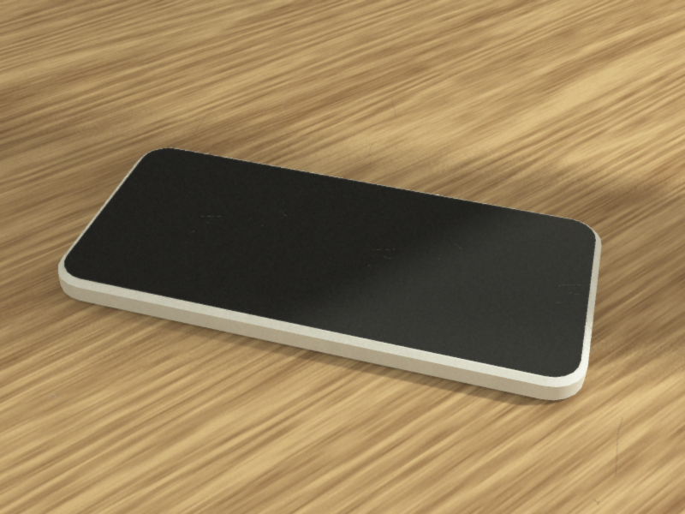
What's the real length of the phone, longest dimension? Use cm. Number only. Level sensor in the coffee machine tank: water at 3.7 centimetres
15
